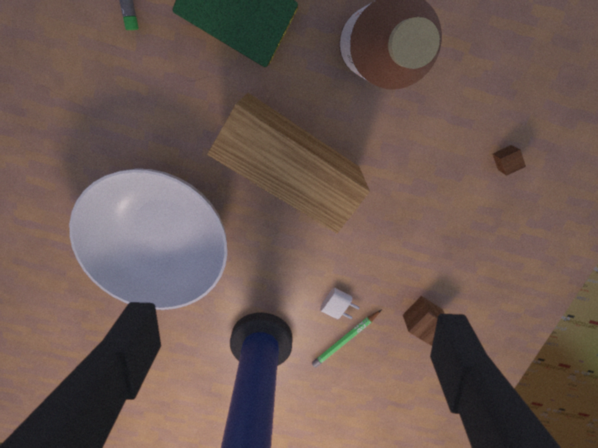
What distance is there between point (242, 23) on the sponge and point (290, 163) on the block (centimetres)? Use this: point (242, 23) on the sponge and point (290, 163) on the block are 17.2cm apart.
17.2cm
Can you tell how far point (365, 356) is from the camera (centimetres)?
71.2cm
